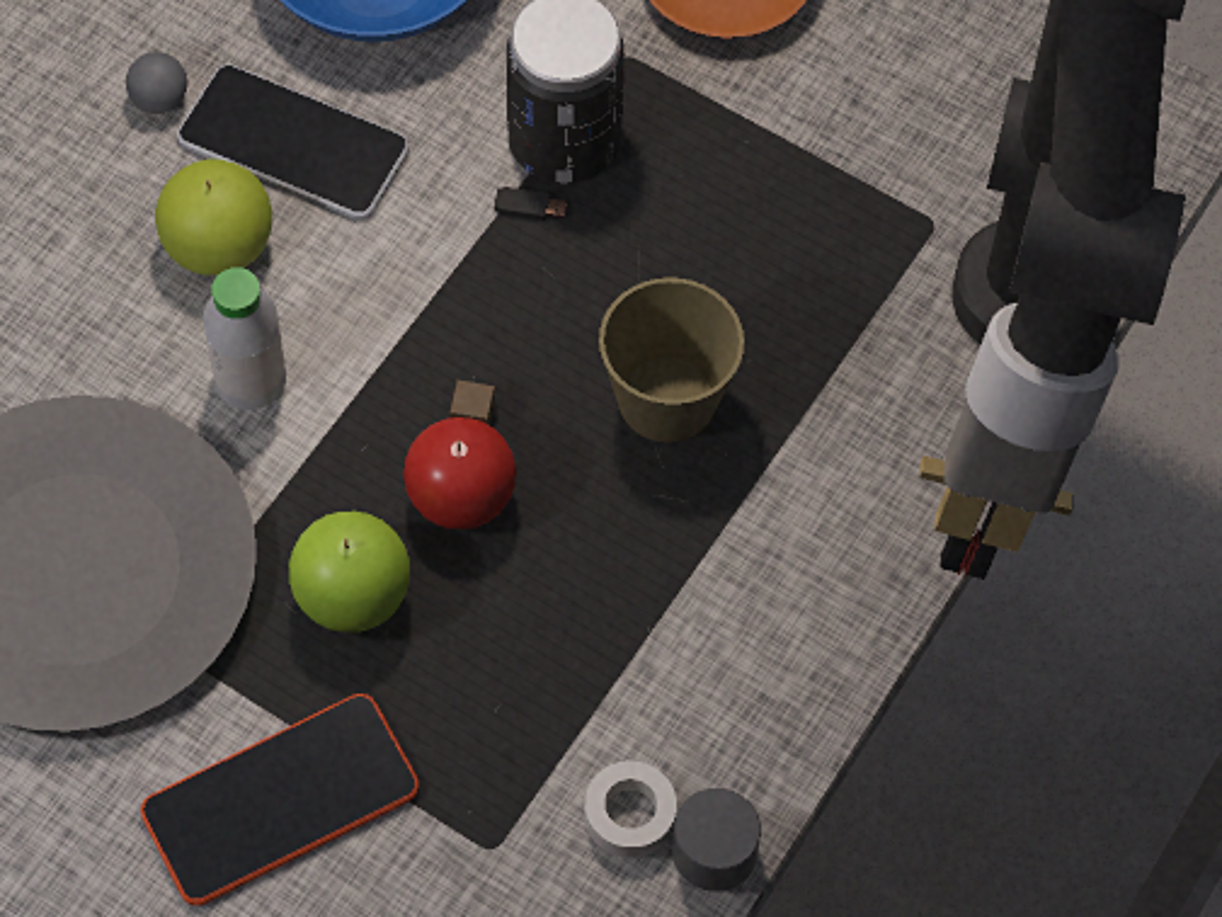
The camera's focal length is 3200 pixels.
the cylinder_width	0.05 meters.
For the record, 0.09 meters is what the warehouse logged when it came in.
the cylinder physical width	0.09 meters.
